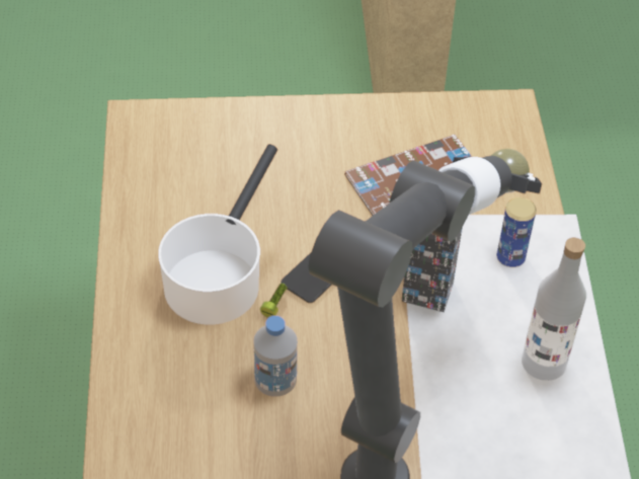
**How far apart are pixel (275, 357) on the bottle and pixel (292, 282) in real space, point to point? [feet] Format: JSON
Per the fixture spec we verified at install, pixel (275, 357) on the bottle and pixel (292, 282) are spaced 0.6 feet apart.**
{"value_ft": 0.6}

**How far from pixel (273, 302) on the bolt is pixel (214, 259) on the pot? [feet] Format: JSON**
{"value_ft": 0.4}

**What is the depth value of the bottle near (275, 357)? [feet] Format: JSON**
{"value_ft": 4.8}

